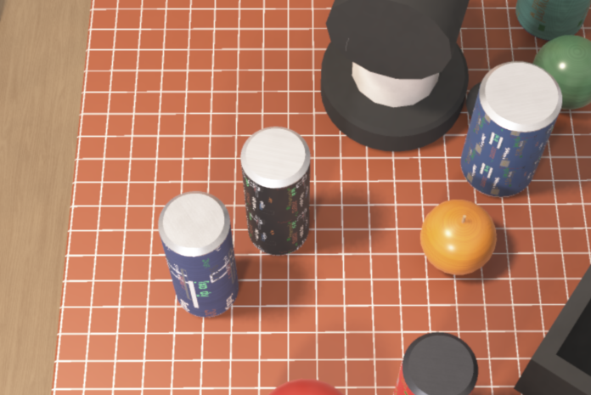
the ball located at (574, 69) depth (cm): 94.4
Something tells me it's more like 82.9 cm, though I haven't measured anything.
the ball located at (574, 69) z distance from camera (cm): 94.4
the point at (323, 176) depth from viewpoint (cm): 96.8
